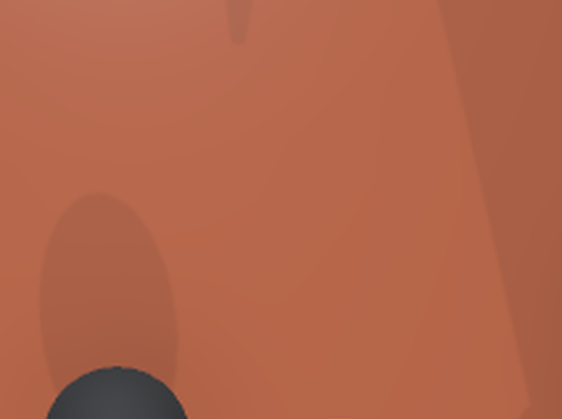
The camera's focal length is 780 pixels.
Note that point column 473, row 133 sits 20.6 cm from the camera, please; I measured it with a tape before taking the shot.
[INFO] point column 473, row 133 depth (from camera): 20.6 cm
